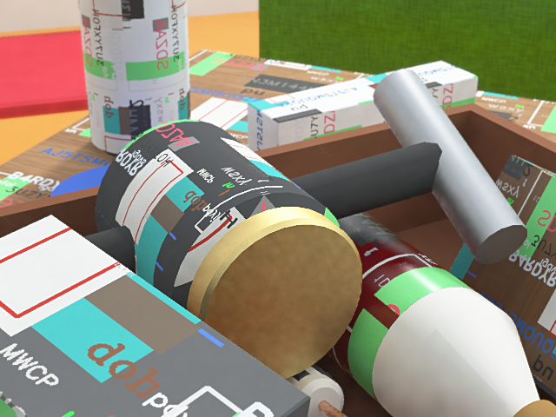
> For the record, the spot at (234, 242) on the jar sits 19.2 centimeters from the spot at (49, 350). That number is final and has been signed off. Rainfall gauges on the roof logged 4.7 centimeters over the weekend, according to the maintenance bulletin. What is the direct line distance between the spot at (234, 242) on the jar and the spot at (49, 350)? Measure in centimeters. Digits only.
19.2
